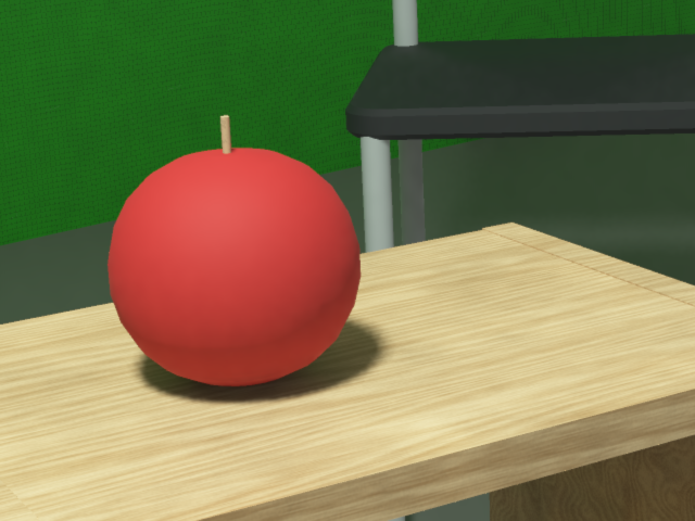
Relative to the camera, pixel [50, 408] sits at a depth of 478 mm.
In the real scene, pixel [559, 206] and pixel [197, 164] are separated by 2650 mm, point to point.
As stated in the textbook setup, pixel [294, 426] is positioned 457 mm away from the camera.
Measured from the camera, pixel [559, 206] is 3090 mm away.
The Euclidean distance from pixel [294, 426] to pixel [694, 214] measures 2615 mm.
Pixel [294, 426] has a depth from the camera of 457 mm.
